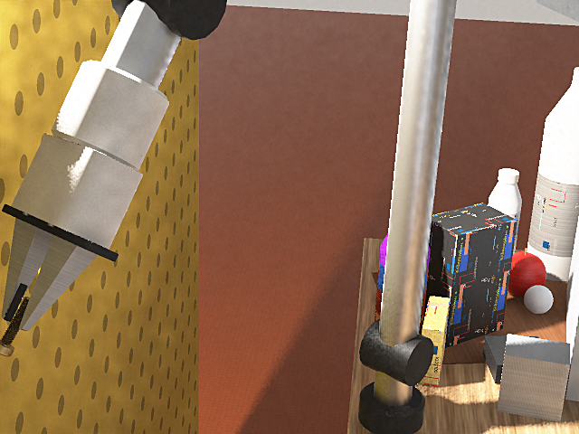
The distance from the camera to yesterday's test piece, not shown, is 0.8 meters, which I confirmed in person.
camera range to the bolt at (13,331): 0.707 meters
